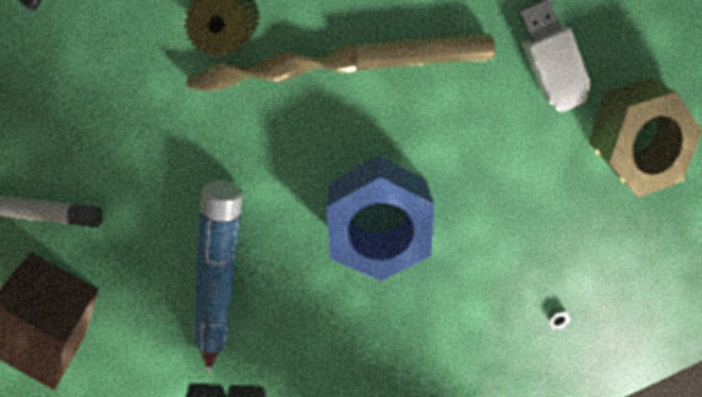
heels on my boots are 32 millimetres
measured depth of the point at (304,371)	243 millimetres
